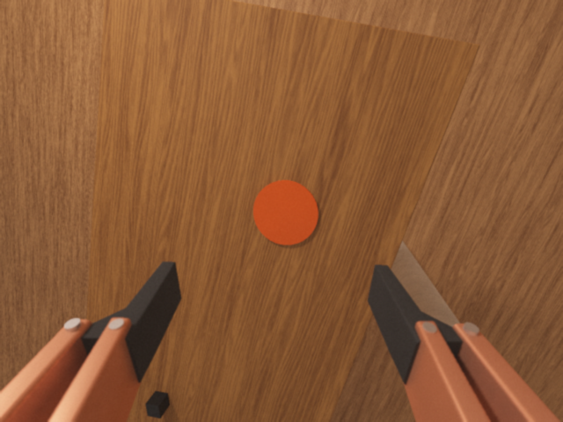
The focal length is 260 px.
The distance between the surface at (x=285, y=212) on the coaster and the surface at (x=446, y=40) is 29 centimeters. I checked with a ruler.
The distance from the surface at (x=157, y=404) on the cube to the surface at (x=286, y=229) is 43.9 centimeters.
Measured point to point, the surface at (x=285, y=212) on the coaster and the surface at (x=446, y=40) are 29 centimeters apart.
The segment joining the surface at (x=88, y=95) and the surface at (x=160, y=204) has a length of 118.6 centimeters.
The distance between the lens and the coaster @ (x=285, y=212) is 39.4 centimeters.
